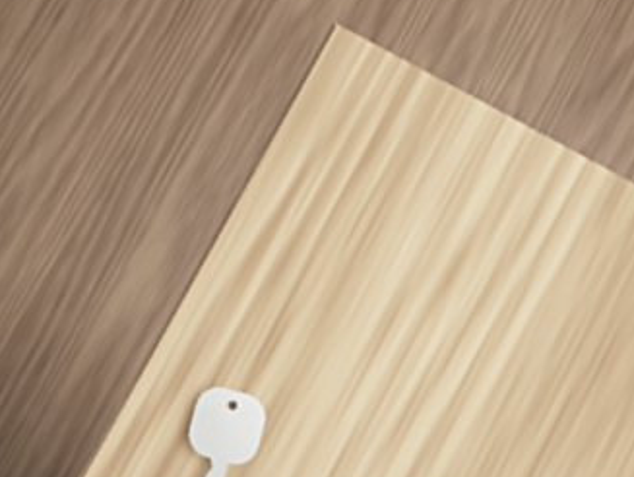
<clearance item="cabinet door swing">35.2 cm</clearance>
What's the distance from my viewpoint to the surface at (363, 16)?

The camera depth at the surface at (363, 16) is 115.7 cm.

